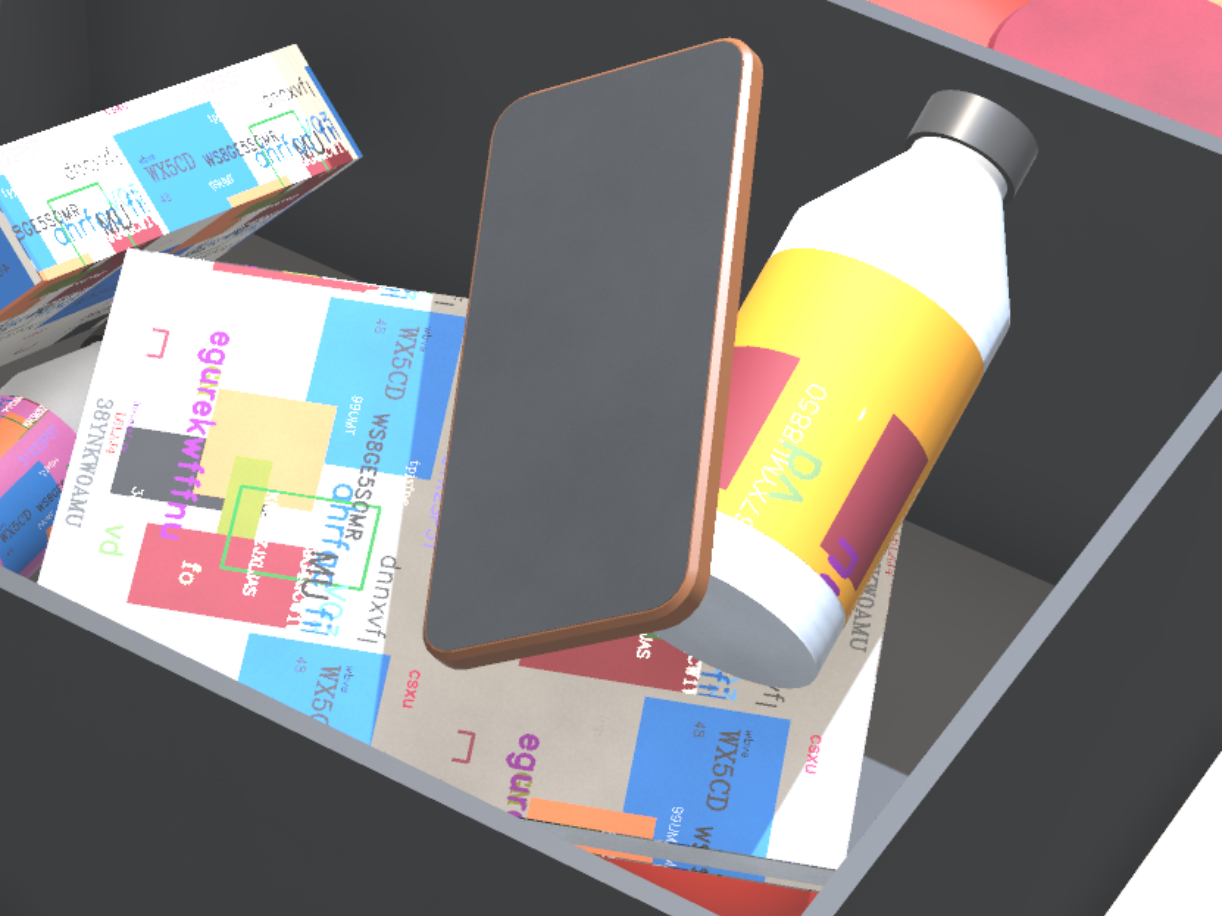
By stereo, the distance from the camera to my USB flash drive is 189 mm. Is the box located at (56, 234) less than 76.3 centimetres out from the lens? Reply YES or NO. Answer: NO
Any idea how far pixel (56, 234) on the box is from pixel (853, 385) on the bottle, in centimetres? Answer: 21.9
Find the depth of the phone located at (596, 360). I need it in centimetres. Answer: 109.2
